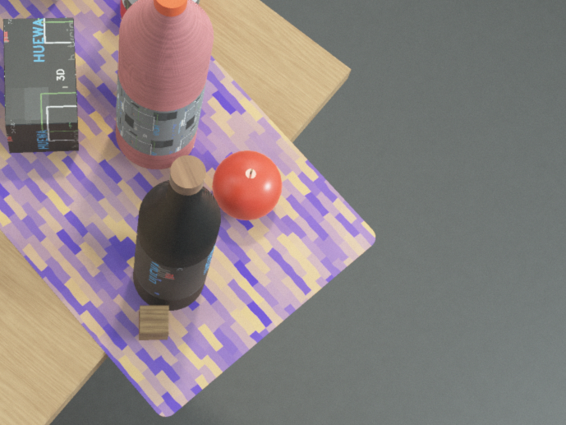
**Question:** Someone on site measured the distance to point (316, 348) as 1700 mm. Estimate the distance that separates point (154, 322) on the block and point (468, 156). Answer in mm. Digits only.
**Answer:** 905

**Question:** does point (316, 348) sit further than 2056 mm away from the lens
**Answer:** No

